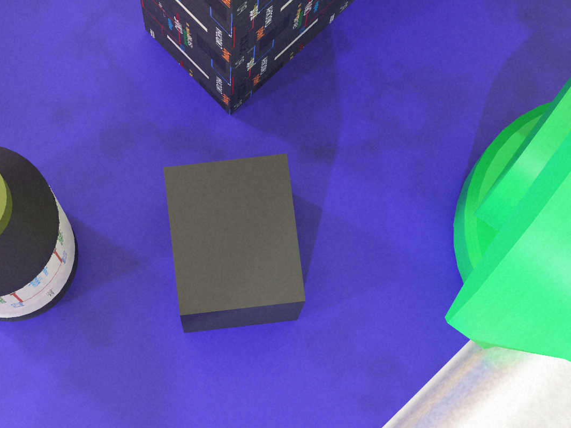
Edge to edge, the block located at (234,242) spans 1.8 in.
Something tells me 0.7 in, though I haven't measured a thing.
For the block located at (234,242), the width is 1.8 in.
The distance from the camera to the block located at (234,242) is 20.9 in.
